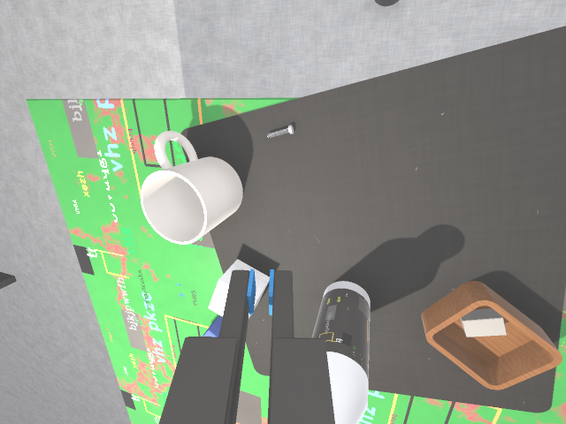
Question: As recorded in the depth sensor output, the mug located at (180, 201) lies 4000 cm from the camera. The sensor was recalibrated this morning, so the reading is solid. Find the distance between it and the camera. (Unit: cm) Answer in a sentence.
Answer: I think there's been a mix-up: it looks like 33.2 cm, not 4000 cm.

